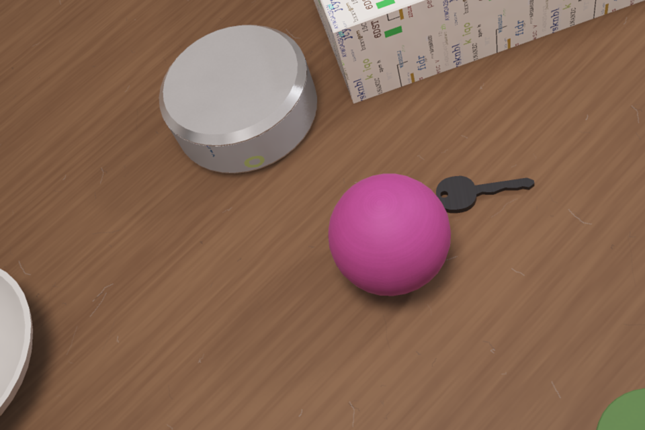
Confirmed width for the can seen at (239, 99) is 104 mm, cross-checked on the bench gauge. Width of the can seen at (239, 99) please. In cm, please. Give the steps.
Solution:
Actual size: about 10.4 cm (given)
There's nothing to calculate: the width is 10.4 cm.
